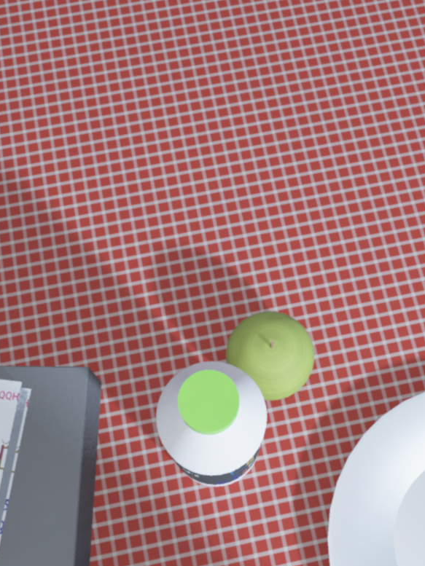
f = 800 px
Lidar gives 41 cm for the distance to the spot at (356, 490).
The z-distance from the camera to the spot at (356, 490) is 41 cm.
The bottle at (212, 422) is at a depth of 30 cm.
